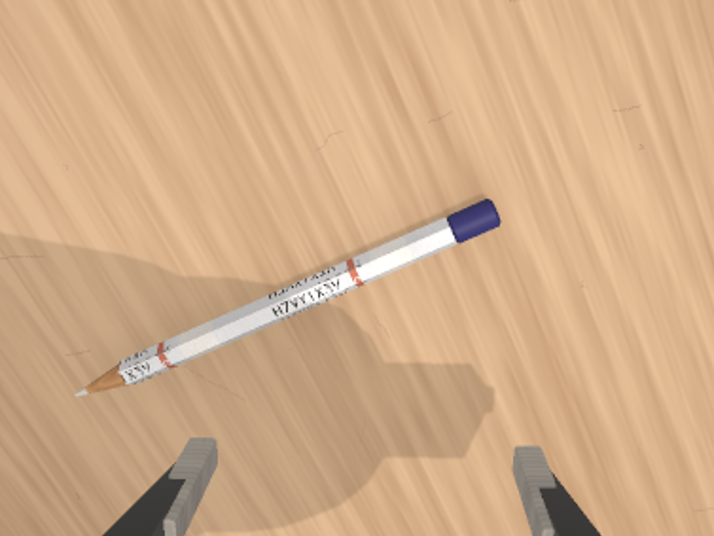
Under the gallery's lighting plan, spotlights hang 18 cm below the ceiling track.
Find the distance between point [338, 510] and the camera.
21.6 cm
